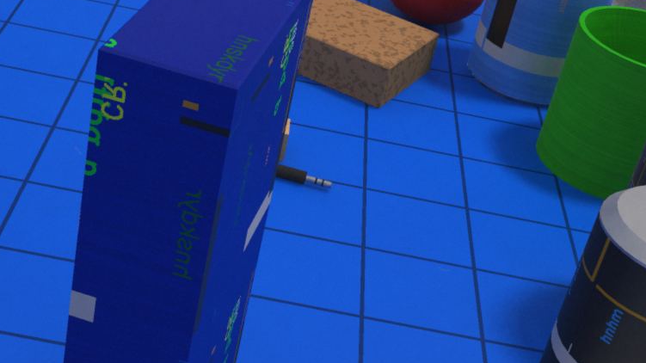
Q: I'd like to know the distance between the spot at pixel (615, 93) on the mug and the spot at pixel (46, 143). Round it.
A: 0.3 meters
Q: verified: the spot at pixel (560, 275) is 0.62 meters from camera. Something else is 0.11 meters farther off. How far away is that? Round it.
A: 0.73 meters
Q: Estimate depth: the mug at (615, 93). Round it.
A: 0.67 meters
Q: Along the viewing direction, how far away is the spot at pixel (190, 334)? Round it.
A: 0.35 meters
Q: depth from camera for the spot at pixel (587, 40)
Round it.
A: 0.68 meters
